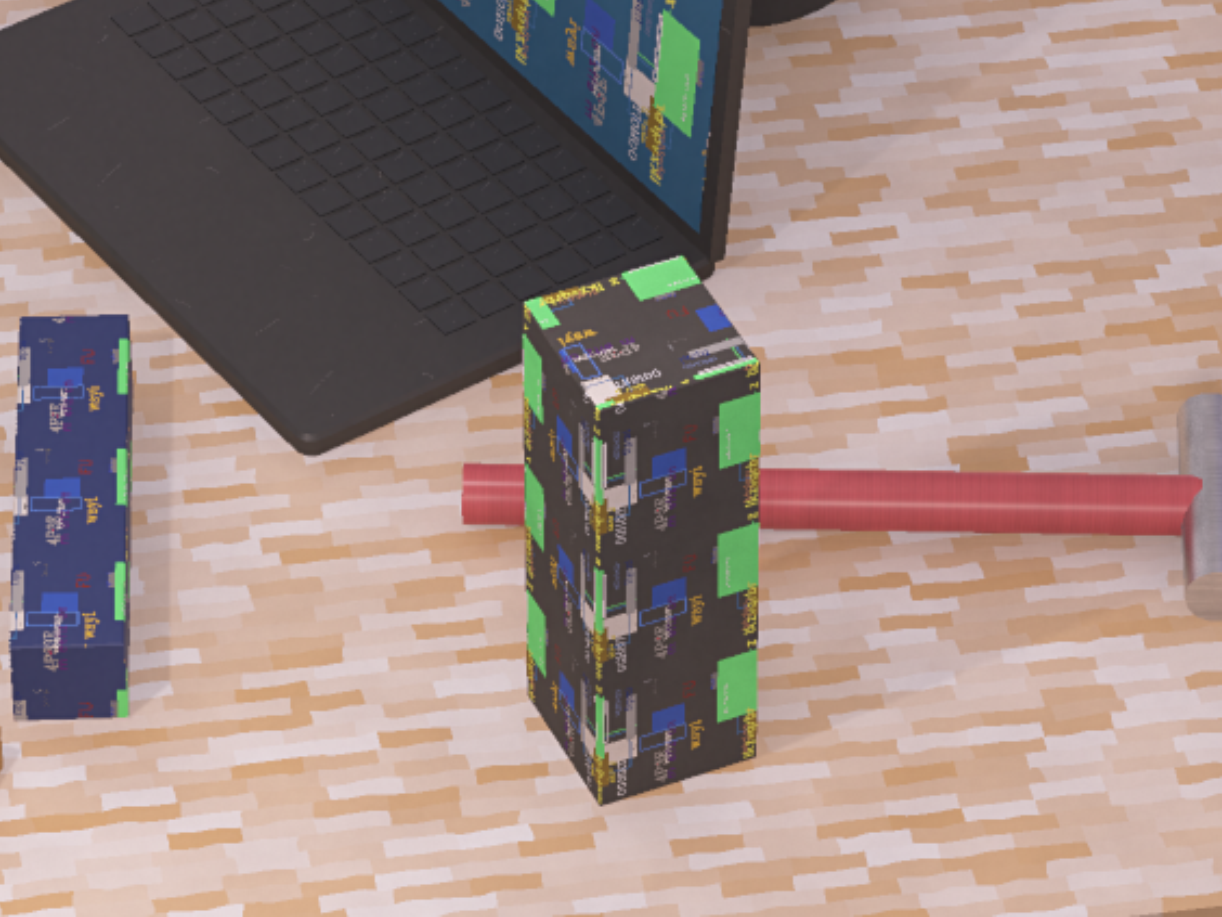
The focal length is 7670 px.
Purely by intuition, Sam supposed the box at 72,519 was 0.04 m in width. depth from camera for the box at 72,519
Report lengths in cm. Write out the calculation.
Physical size ≈ 4.7 cm
Edge pixels: (13, 517), (130, 518)
Size in pixels = sqrt((130 - 13)^2 + (518 - 517)^2) = 117 px
Distance from the camera = focal length * physical size / size in pixels = 7670 * 4.7 / 117 = 308.1 cm
